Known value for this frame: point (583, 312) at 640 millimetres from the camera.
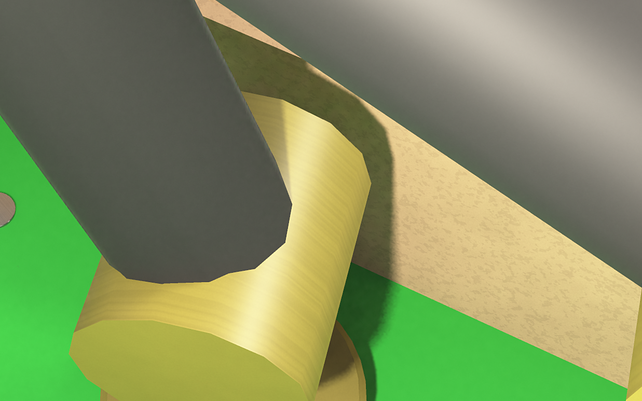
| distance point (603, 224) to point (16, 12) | 170 millimetres. |
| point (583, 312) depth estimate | 640 millimetres. |
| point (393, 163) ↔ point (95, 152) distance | 212 millimetres. |
